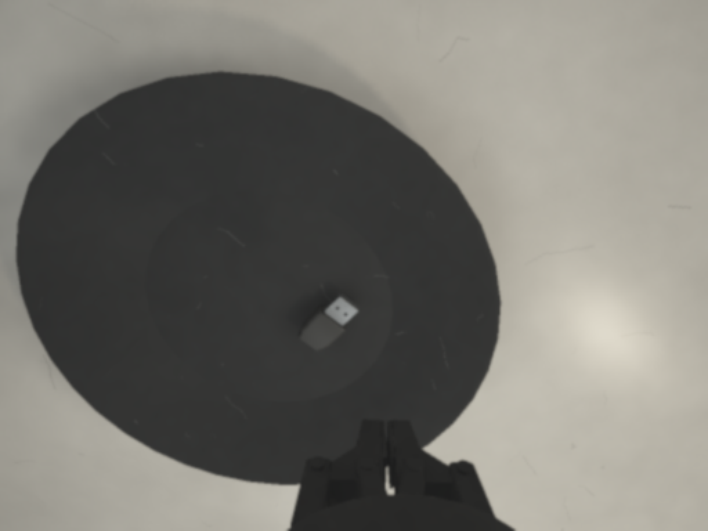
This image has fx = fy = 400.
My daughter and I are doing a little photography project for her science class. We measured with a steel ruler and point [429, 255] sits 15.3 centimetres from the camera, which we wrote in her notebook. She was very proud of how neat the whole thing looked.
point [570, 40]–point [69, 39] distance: 16.8 centimetres
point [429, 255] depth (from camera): 15.3 centimetres
